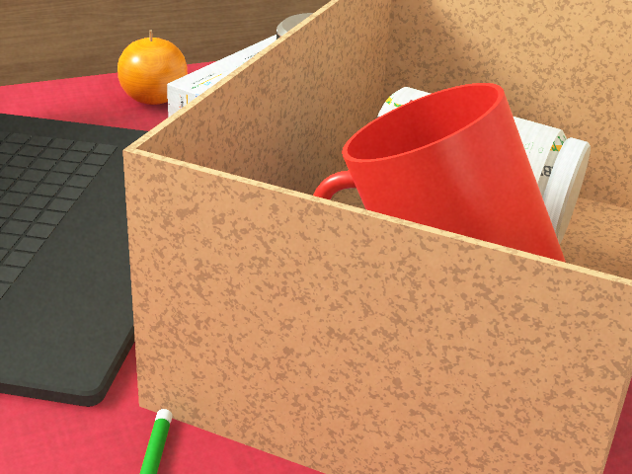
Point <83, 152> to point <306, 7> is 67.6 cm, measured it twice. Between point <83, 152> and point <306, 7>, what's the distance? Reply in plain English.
67.6 cm, as you mentioned.
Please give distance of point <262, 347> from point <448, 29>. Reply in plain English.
51.7 cm
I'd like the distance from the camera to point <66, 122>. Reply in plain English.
It's 121 cm away.
